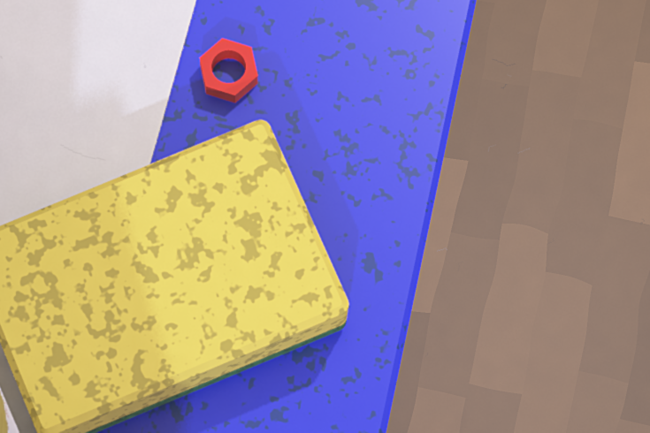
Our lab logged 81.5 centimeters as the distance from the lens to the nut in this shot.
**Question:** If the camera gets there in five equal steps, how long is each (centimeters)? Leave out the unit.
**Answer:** 16.3

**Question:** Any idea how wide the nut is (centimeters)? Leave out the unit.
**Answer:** 1.5

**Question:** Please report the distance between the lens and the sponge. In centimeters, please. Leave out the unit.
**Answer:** 77.6

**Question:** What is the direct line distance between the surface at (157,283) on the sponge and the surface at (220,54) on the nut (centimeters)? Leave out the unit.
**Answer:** 7.4

